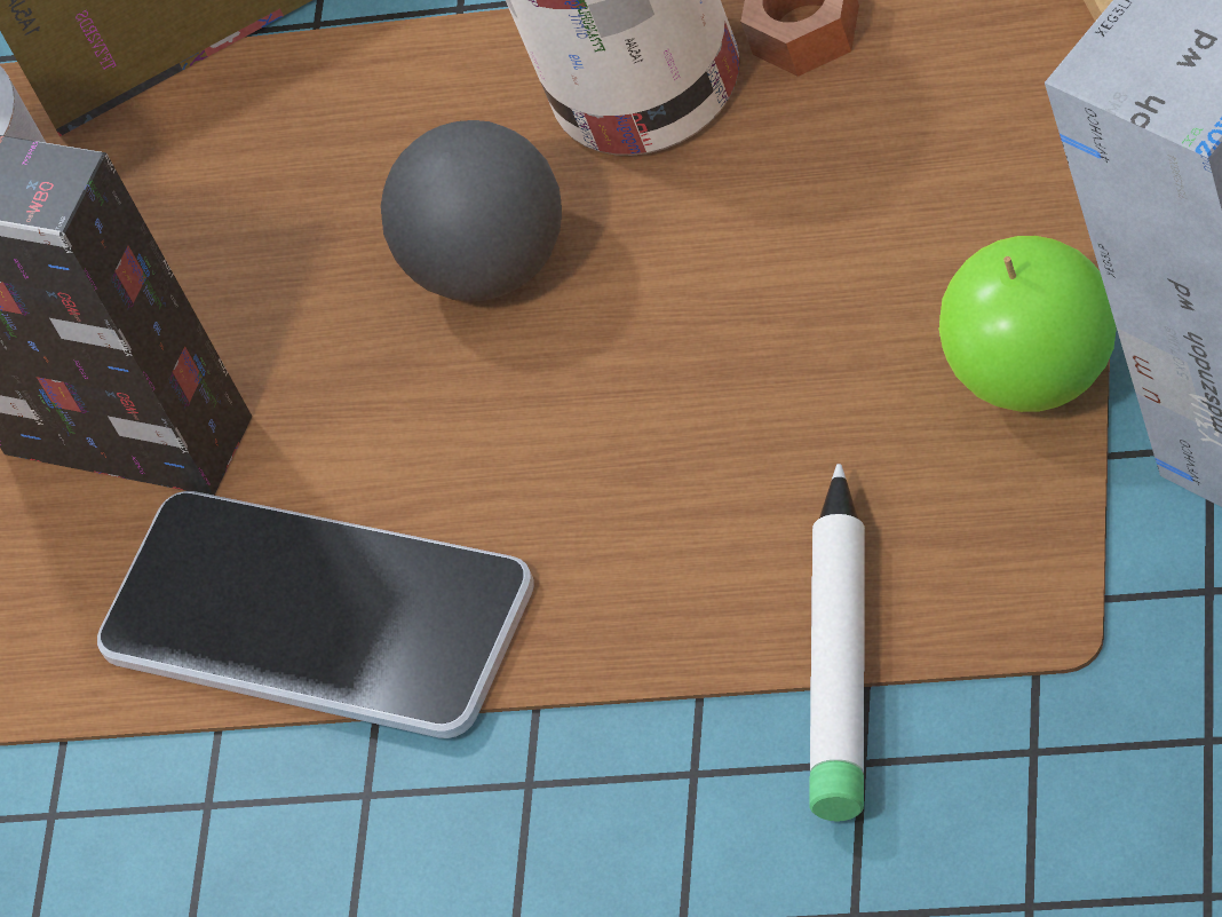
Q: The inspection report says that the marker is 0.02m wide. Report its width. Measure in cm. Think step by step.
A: Actual size: about 2.0 cm, as given
So the width is 2.0 cm.
